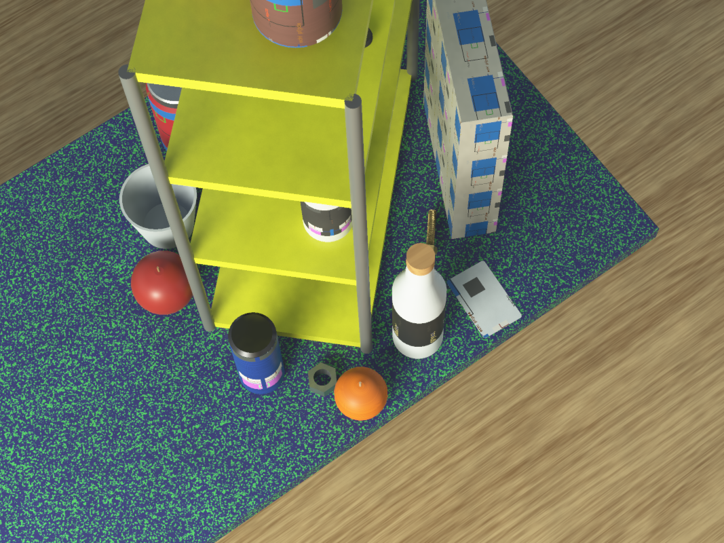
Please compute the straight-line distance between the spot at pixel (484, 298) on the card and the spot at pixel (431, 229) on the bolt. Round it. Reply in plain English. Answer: Estimated: 0.1 m.
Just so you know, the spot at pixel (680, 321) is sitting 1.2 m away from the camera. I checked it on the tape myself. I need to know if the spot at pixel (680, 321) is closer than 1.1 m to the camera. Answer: nope
